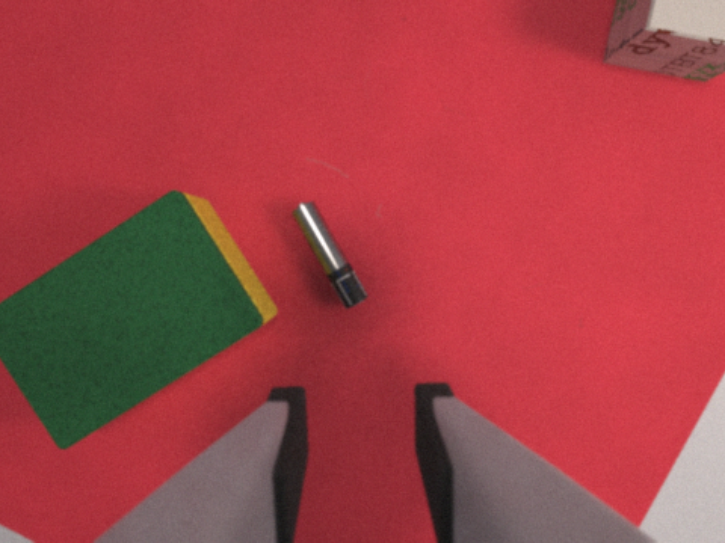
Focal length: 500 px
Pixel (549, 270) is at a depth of 20.2 centimetres.
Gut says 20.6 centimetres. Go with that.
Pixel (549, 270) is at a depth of 20.2 centimetres.
